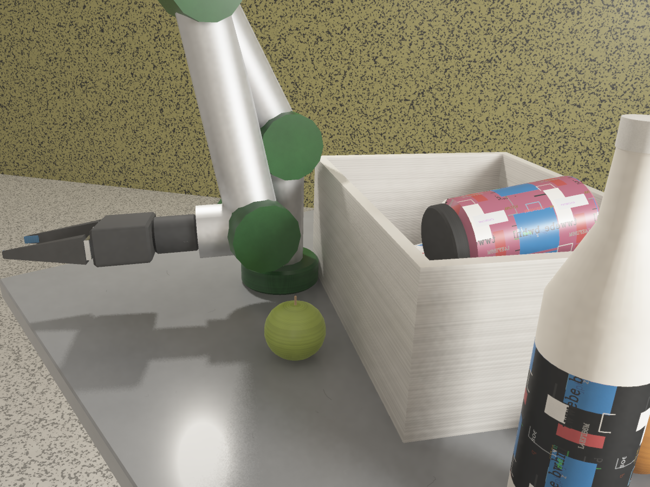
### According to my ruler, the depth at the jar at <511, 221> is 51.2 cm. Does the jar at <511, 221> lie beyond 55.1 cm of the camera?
No

